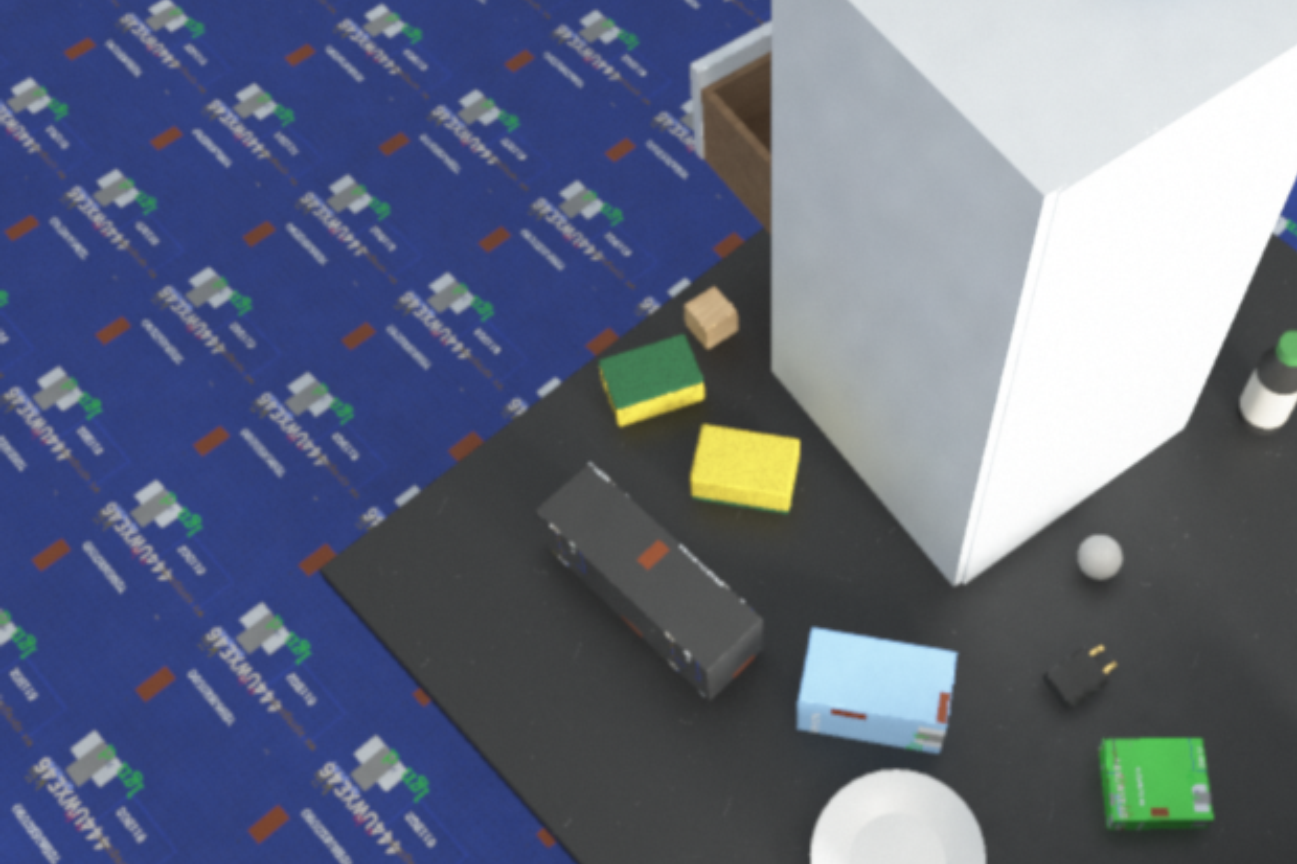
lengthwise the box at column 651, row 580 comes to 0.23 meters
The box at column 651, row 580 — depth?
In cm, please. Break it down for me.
True span = 23.0 cm (from the question)
Edge pixels: (558, 491), (742, 666)
Span in pixels = √((742 - 558)² + (666 - 491)²) = 254 px
Focal length ≈ 1660 px
Distance = focal length · true span / span in pixels = 1660 · 23.0 / 254 = 150.3 cm
